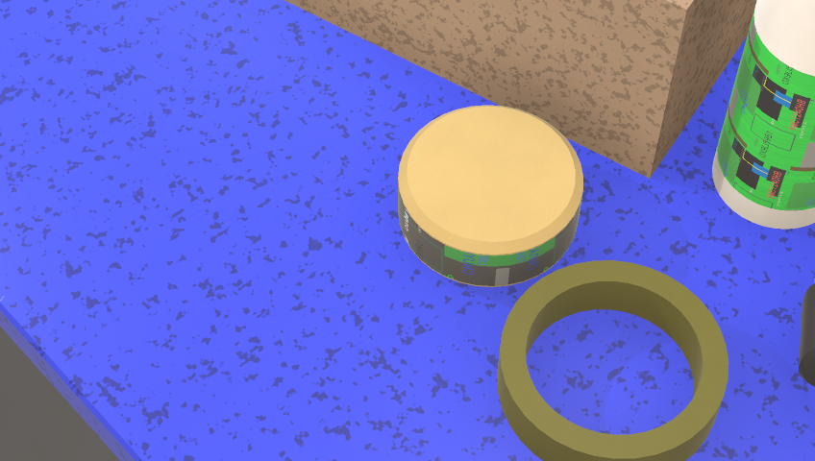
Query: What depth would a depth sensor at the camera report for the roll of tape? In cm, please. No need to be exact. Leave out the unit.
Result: 71
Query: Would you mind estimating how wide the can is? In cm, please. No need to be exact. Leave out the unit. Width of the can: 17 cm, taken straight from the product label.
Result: 17
